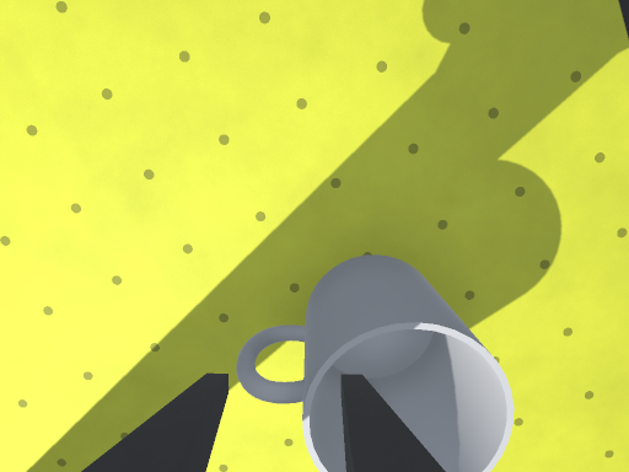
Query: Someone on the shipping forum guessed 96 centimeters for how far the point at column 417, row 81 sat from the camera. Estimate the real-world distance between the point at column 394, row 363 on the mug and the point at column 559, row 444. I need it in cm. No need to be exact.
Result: 14 centimeters
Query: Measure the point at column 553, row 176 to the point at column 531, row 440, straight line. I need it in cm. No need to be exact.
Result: 20 centimeters
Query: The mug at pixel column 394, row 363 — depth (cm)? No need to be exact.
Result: 29 centimeters
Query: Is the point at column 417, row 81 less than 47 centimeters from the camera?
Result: Yep
